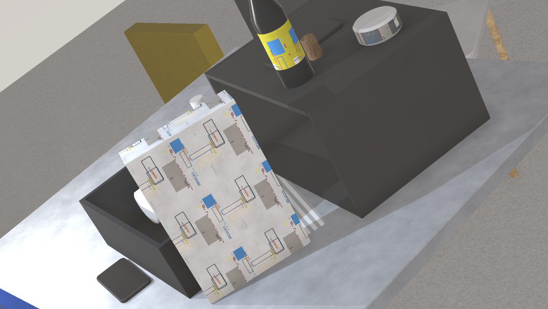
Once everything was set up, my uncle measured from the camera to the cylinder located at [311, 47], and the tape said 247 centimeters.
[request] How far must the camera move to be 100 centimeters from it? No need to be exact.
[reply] 147 centimeters.
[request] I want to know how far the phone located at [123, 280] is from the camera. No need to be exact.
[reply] 263 centimeters.
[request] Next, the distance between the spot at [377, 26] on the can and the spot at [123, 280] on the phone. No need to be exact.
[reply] 91 centimeters.
